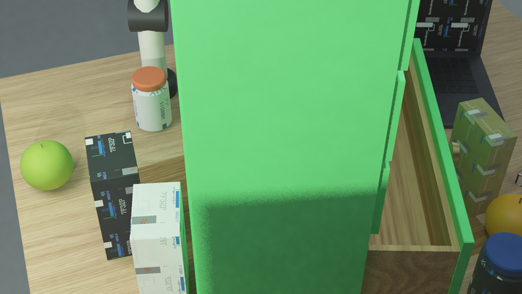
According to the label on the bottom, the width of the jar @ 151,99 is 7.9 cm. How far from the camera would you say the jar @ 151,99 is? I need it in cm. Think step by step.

Physical size ≈ 7.9 cm (from the question)
Edges: (133, 100), (169, 97)
Apparent size = √((169 - 133)² + (100 - 97)²) = 36 px
Focal length ≈ 710 px
Depth = focal length · physical size / apparent size = 710 · 7.9 / 36 = 155.8 cm
